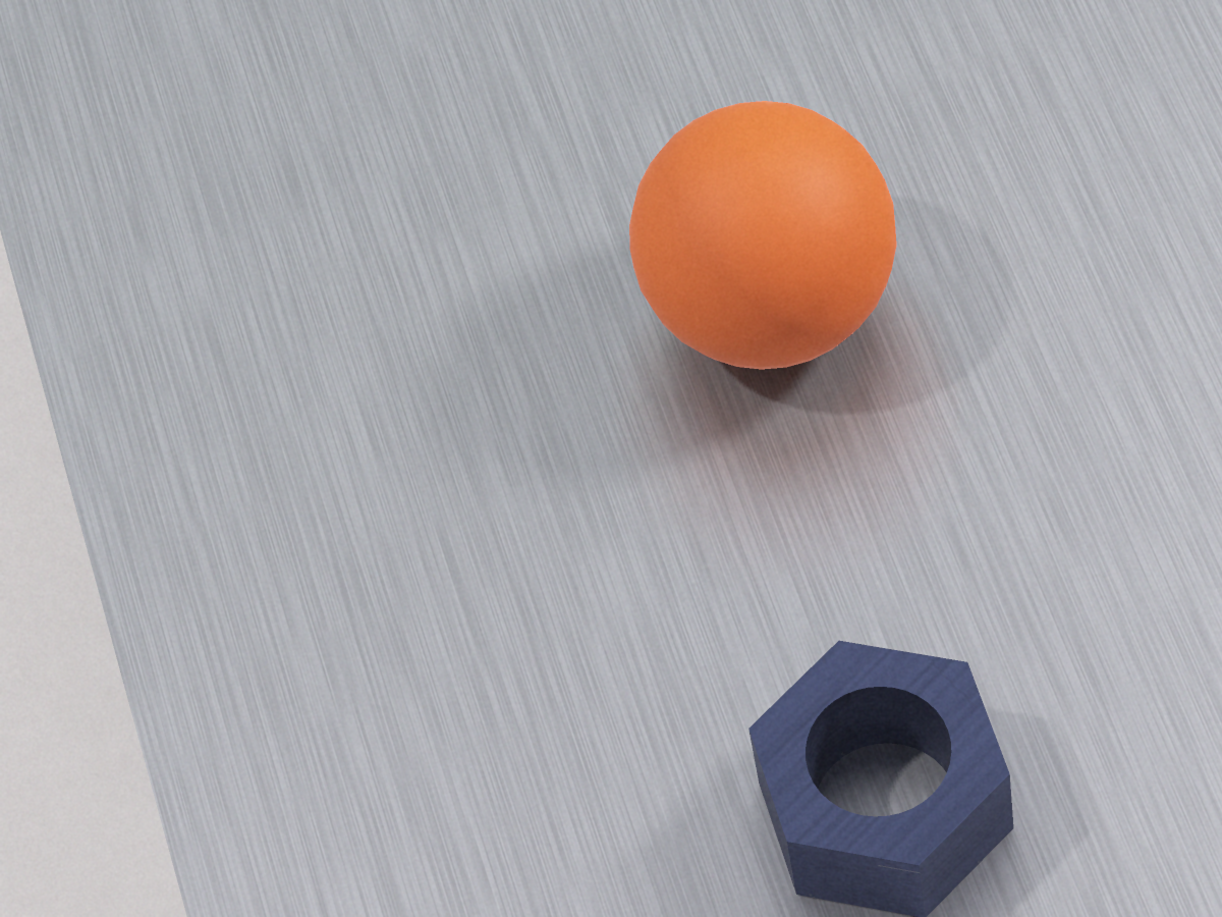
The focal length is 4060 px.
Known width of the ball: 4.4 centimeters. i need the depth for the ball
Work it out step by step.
Actual span = 4.4 cm, as given
Edges: (631, 246), (894, 224)
Span in pixels = √((894 - 631)² + (246 - 224)²) = 264 px
Distance from the camera = focal length × actual span / span in pixels = 4060 × 4.4 / 264 = 67.7 cm
